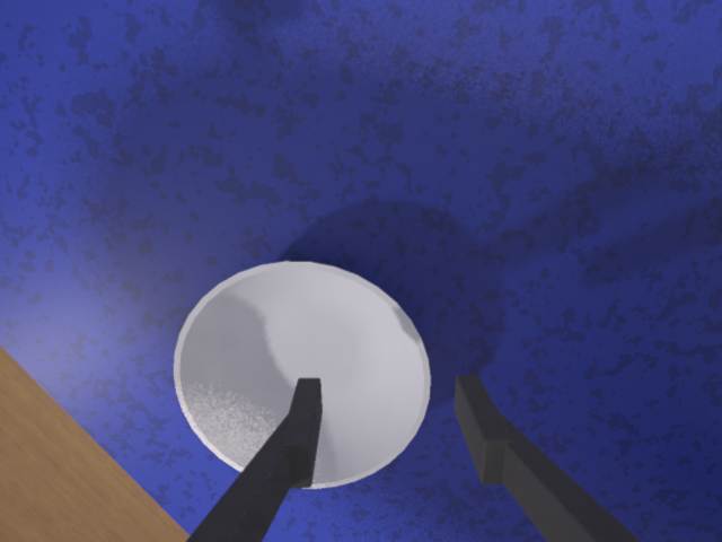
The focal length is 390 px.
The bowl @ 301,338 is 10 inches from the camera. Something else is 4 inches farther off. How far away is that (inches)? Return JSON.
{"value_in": 14}
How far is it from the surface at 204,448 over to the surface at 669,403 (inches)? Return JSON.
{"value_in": 13}
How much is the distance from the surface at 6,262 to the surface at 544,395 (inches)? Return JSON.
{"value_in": 14.5}
